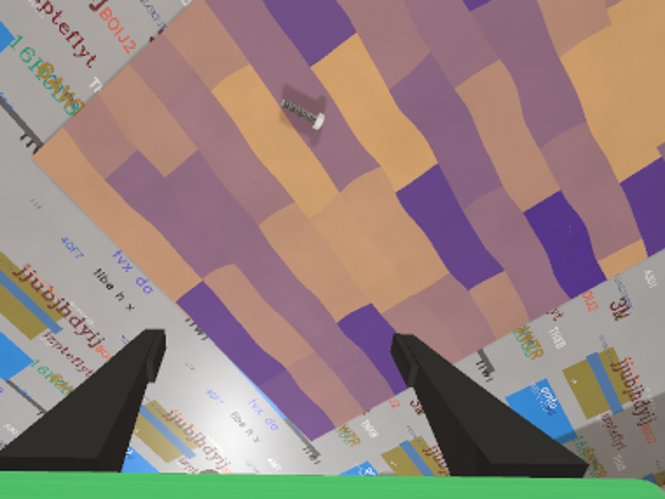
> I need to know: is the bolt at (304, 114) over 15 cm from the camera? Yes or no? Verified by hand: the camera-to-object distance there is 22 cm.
Yes
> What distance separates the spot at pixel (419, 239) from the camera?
27 cm
